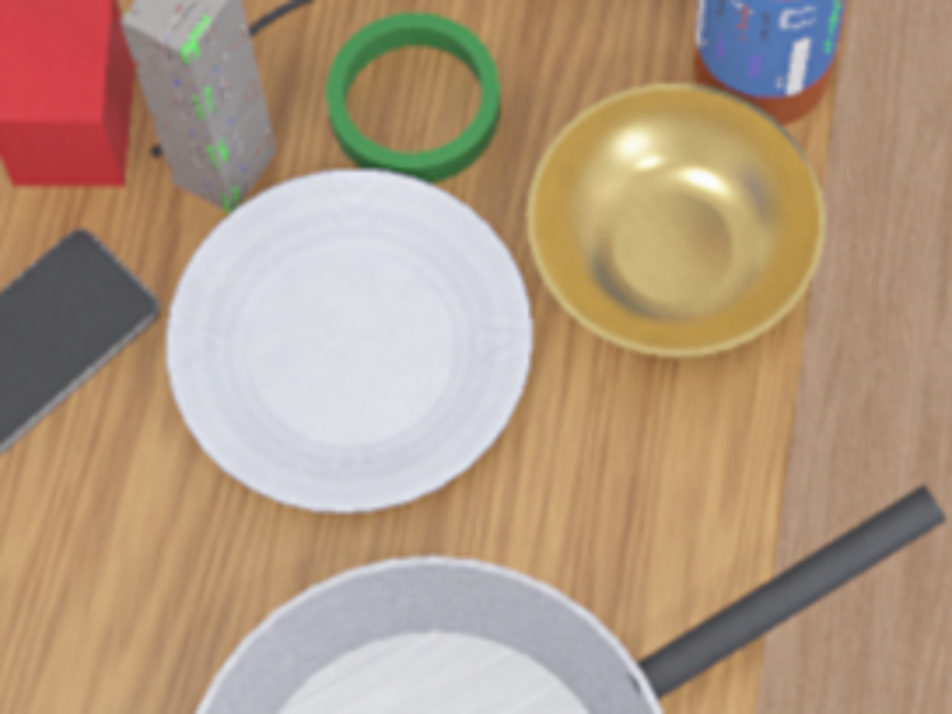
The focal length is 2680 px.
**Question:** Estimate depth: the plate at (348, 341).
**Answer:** 1.42 meters

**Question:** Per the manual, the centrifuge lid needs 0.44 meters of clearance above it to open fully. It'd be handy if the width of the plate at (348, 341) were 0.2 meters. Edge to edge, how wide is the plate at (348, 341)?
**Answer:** 0.19 meters

